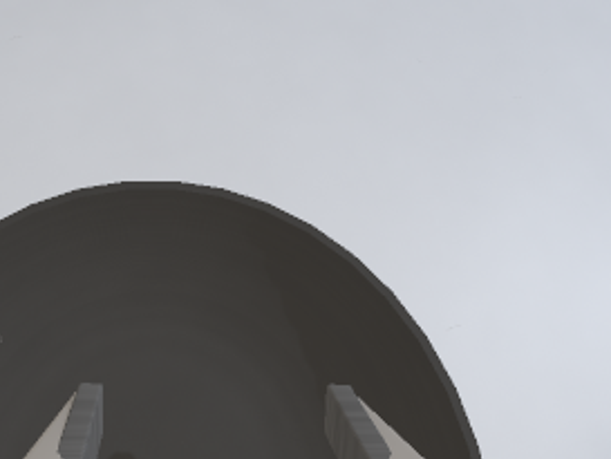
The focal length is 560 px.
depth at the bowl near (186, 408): 7.3in
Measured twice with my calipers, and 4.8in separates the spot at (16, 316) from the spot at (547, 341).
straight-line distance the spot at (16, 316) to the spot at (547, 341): 4.8in
